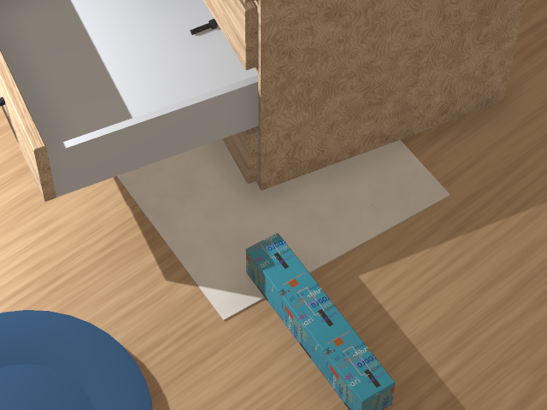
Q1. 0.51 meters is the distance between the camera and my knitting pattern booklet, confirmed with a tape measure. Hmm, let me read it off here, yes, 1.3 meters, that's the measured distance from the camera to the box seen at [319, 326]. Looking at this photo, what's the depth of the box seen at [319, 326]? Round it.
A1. 1.3 meters

